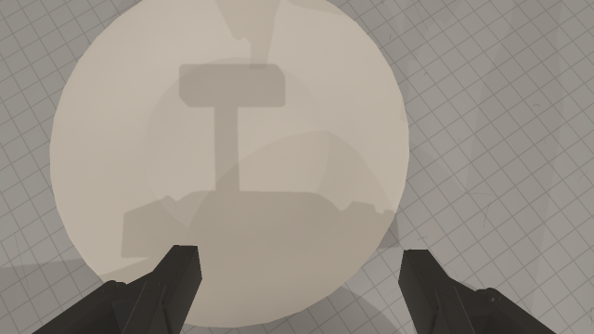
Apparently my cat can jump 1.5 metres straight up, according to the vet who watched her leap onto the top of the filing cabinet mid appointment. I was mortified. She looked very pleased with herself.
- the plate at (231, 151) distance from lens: 0.208 metres.
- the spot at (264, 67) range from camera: 0.217 metres.
